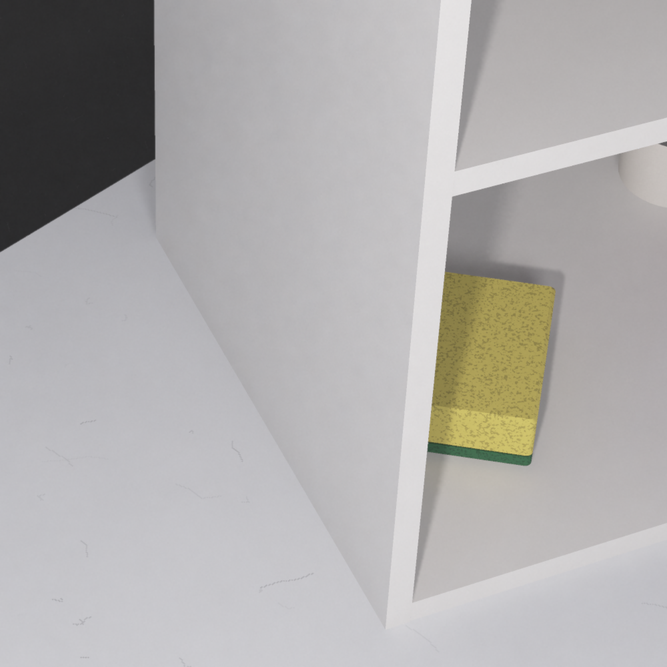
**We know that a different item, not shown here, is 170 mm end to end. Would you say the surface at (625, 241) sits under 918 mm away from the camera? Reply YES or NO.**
NO.

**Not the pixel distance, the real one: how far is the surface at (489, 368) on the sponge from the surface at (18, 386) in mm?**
About 232 mm.

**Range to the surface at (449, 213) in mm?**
About 963 mm.

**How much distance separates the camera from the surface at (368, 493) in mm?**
About 1098 mm.

